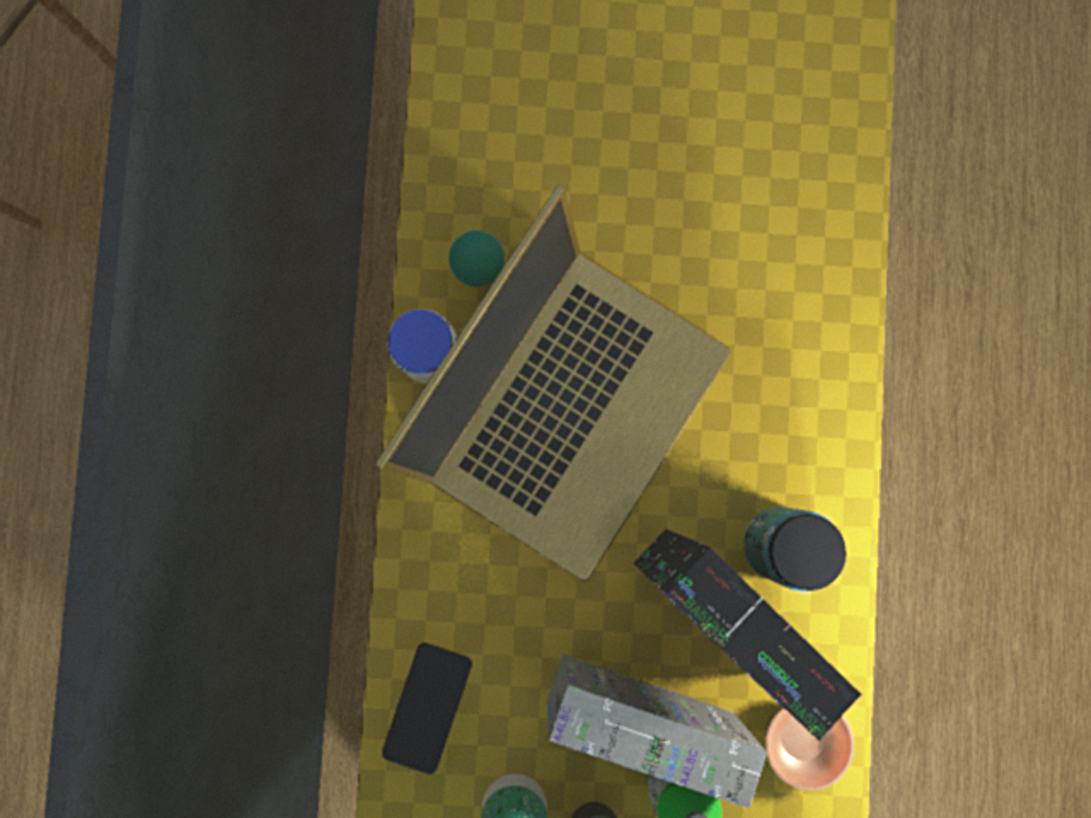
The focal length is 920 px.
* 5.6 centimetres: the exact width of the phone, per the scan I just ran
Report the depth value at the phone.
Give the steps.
True span ≈ 5.6 cm (from the question)
Edge pixels: (399, 699), (454, 717)
Span in the image = √((454 − 399)² + (717 − 699)²) = 58 px
Depth = focal length × true span ÷ span in the image = 920 × 5.6 ÷ 58 = 88.8 cm
